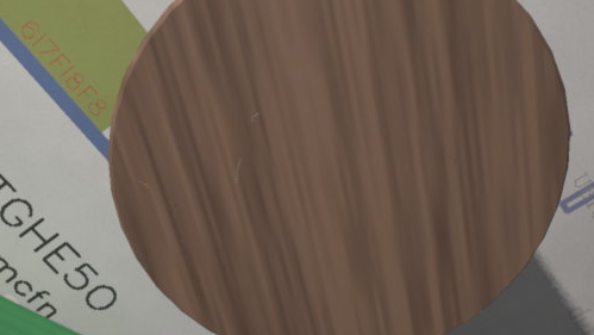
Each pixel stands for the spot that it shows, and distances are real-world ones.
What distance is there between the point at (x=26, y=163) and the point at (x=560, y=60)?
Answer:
~0.153 metres
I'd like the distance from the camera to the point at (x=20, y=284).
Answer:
~0.148 metres
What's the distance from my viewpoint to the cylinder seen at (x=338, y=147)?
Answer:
~0.05 metres
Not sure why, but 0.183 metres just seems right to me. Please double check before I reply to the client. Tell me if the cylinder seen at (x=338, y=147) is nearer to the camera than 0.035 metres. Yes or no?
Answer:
no
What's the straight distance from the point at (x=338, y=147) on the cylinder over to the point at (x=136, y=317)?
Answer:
~0.13 metres
